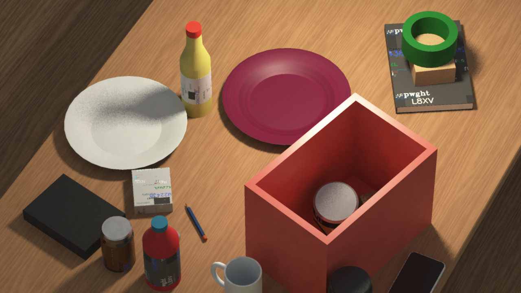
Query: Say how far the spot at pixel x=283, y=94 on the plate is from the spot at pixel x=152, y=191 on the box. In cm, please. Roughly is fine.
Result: Approximately 36 centimetres.
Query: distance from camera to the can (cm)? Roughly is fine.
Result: About 403 centimetres from the camera.
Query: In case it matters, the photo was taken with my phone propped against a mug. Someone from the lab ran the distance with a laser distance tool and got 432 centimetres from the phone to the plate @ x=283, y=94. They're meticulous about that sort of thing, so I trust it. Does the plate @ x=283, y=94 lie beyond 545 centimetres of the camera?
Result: No.
